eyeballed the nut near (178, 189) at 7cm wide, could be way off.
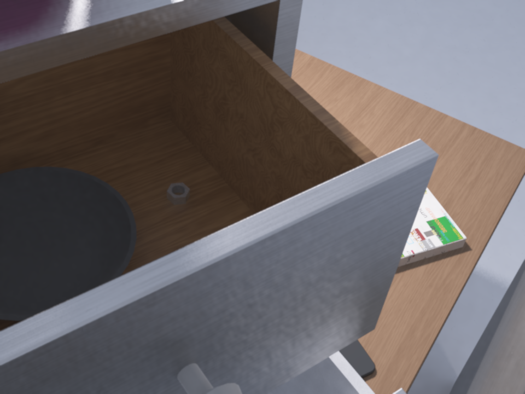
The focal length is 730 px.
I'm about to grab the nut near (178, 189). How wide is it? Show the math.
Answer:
Distance: about 46.4 cm
Edges: (167, 193), (189, 193)
Size in the image = 189 - 167 = 22 px
Physical size = distance * size in the image / focal length = 46.4 * 22 / 730 = 1.4 cm
